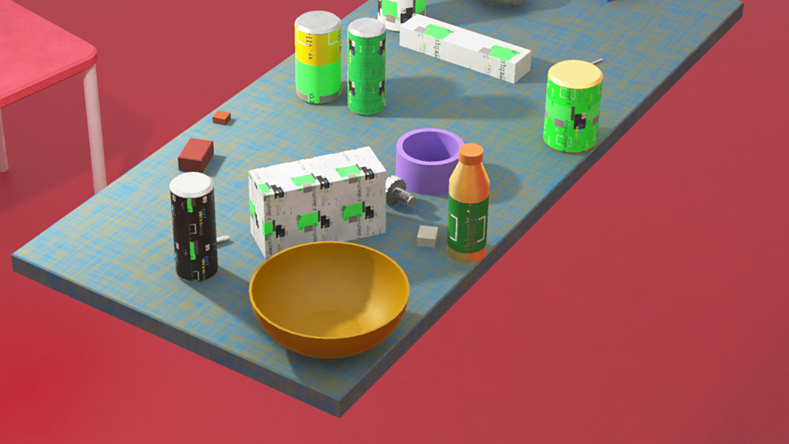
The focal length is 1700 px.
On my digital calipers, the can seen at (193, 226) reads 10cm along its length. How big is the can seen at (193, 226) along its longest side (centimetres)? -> 10cm
